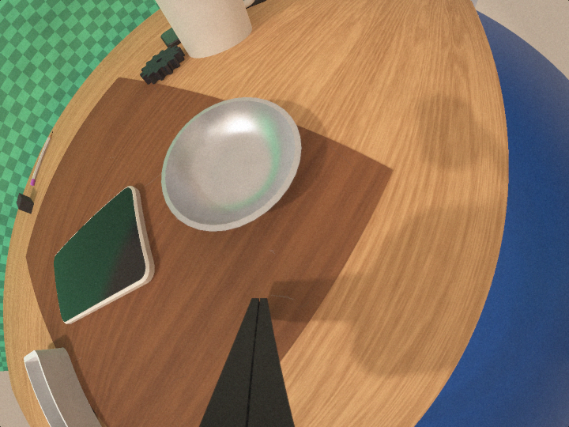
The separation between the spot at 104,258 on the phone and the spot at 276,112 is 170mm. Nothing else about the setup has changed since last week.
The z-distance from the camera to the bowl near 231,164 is 139mm.
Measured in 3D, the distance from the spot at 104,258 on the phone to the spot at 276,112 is 170mm.
